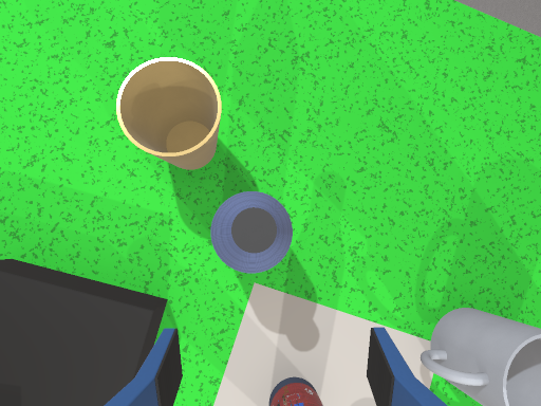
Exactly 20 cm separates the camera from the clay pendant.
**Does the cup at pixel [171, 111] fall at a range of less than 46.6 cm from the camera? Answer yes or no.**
yes

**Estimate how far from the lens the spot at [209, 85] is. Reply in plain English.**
Its depth is about 29.1 cm.

